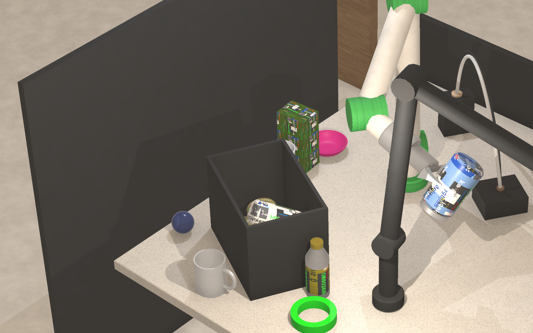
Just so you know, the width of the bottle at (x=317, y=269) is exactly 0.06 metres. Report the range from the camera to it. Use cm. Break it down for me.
Physical size ≈ 6.0 cm (as stated)
Opposite edges: (305, 267), (329, 267)
Apparent size = 329 − 305 = 24 px
Focal length ≈ 1720 px
Depth = focal length × physical size ÷ apparent size = 1720 × 6.0 ÷ 24 = 430.0 cm
